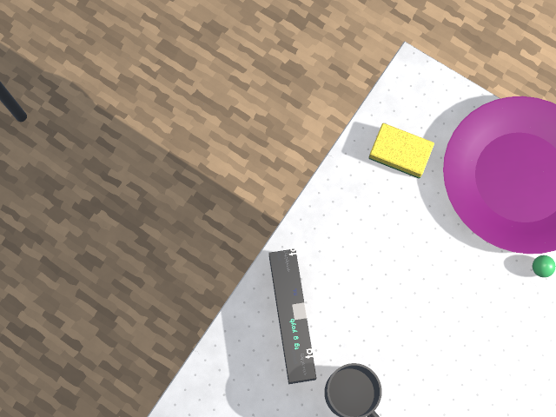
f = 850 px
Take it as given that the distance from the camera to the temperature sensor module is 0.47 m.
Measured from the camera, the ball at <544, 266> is 1.32 m away.
